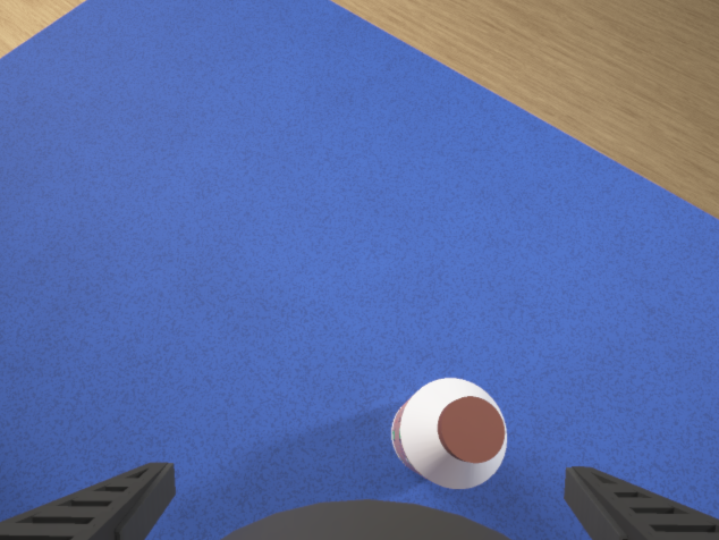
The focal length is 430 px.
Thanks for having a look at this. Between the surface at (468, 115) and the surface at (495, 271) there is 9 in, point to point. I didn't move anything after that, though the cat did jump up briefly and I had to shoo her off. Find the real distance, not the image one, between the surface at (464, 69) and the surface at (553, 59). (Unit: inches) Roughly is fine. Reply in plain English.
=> 16 in
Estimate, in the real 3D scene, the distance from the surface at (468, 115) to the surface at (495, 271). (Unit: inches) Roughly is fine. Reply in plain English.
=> 9 in, going by the figure you gave.
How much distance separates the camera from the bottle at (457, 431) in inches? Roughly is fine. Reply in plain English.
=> Depth: 10 in.
